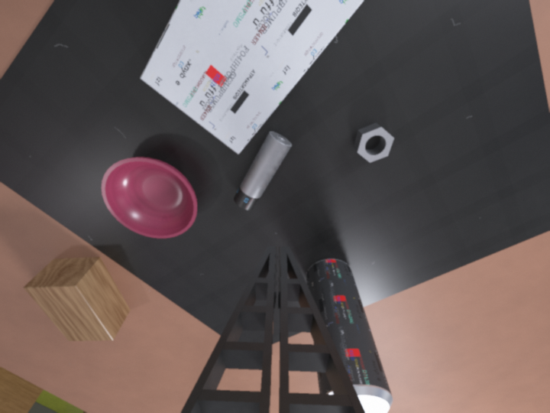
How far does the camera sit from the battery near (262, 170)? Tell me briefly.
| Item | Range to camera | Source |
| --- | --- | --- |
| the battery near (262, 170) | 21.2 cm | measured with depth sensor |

The camera is 21.2 cm from the battery near (262, 170).

